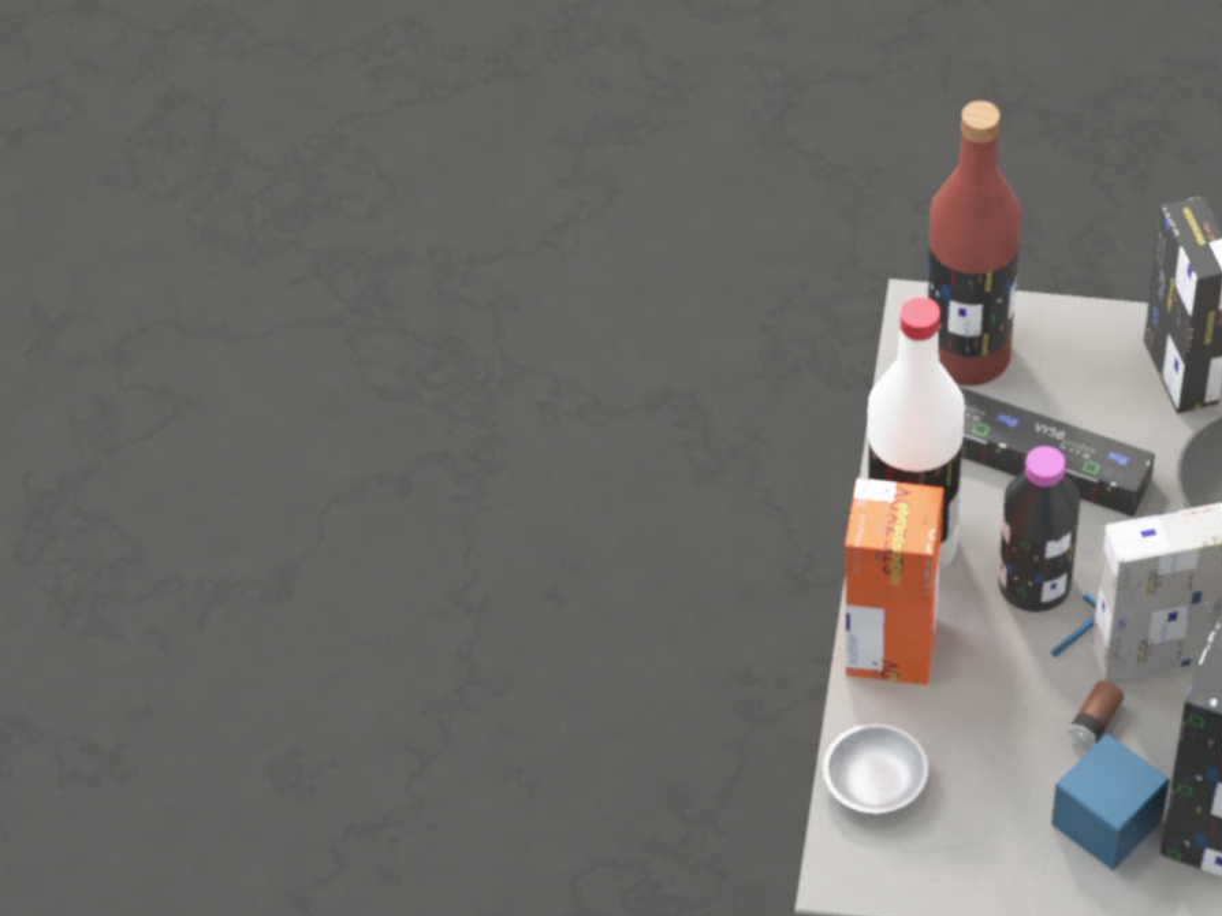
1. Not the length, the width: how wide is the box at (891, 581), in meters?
0.07 m
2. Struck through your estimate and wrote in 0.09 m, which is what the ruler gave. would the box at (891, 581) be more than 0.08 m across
yes
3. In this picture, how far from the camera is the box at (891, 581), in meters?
3.03 m
